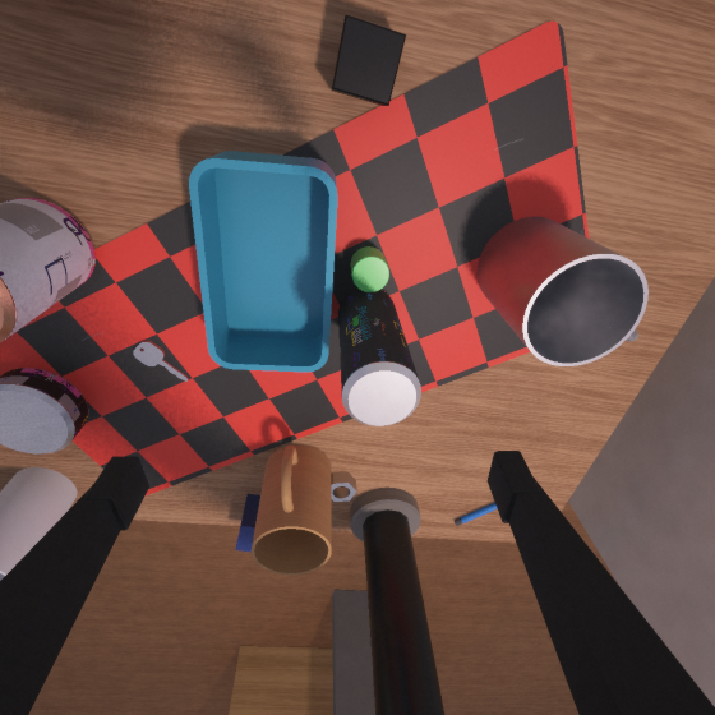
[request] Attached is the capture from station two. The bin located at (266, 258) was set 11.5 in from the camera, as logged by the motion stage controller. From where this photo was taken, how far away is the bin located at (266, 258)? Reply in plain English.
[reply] From what you told me, 11.5 in.
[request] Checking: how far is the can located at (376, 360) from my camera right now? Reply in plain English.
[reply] The depth is 8.6 in.
